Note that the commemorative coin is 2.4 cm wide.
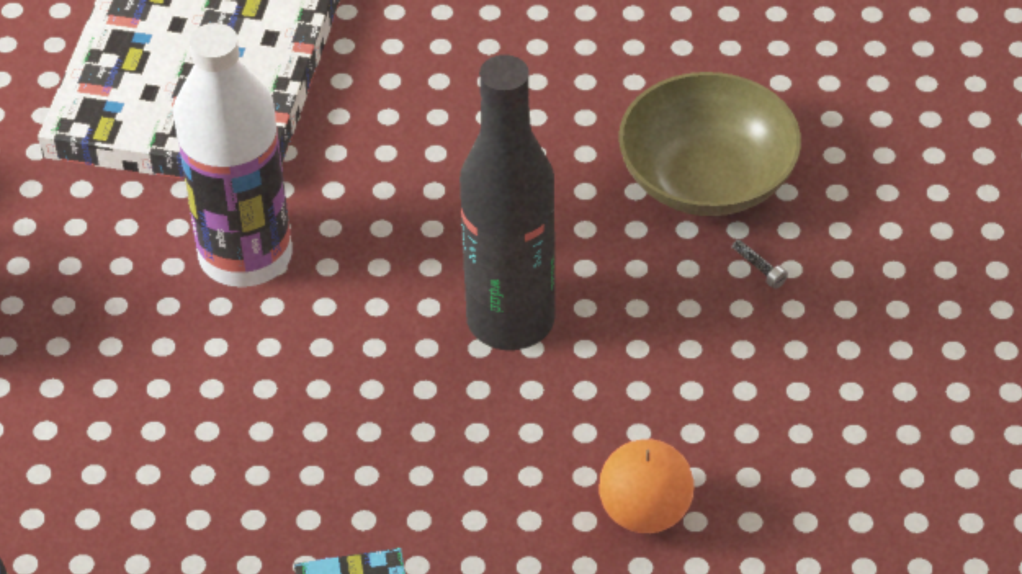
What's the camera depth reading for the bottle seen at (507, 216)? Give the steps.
Actual span ≈ 5.8 cm
Endpoints: (461, 201), (553, 201)
Span in the image = 553 − 461 = 92 px
Focal length ≈ 2640 px
Depth = focal length × actual span ÷ span in the image = 2640 × 5.8 ÷ 92 = 166.4 cm
